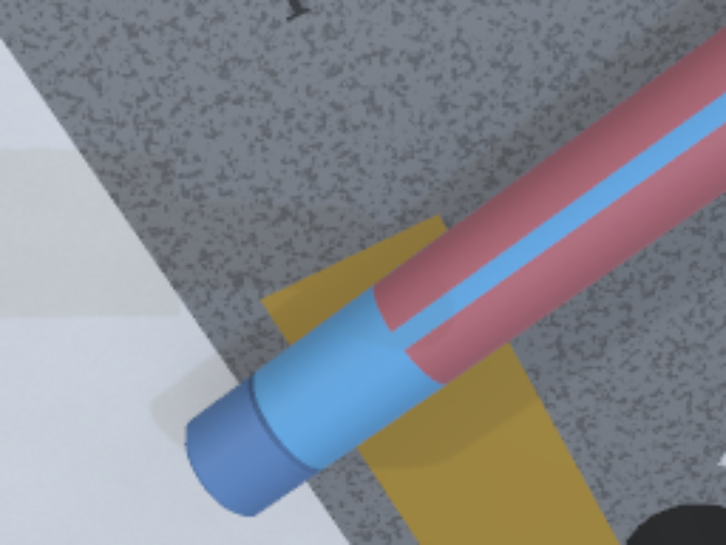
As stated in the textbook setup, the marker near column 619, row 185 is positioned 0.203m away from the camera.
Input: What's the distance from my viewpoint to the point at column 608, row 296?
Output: approx. 0.238m
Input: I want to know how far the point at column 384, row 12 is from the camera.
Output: approx. 0.208m
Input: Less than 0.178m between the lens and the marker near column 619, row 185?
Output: no
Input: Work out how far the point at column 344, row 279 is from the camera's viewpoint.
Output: approx. 0.233m
